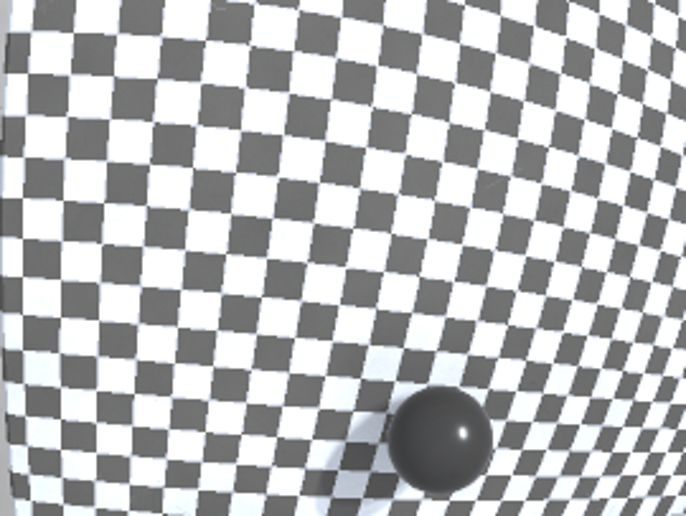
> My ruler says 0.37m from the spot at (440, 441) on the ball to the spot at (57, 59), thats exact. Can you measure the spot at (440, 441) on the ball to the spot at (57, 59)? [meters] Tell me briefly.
0.37m, going by the figure you gave.
